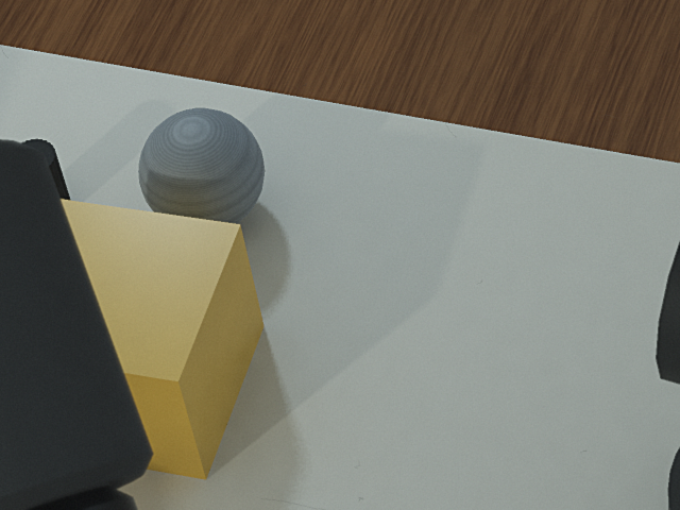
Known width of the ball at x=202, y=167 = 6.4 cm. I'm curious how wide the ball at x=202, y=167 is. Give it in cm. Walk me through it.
Physical size ≈ 6.4 cm (given)
So the width is 6.4 cm.
